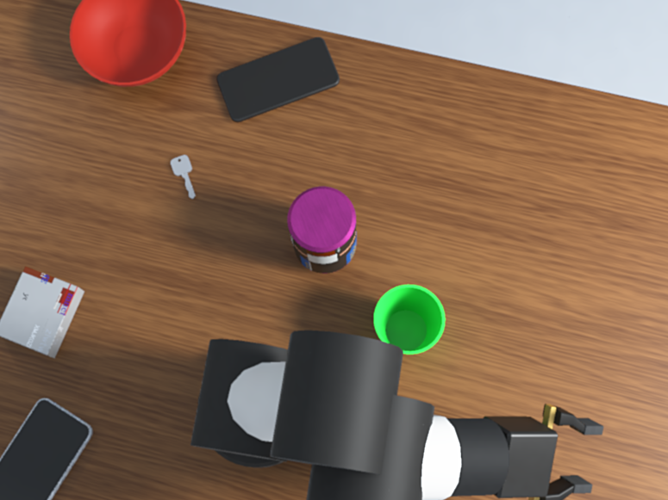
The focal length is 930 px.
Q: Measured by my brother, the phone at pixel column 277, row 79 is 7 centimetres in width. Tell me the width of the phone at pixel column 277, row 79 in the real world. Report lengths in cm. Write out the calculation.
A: Physical size ≈ 7.0 cm (from the question)
So the width is 7.0 cm.
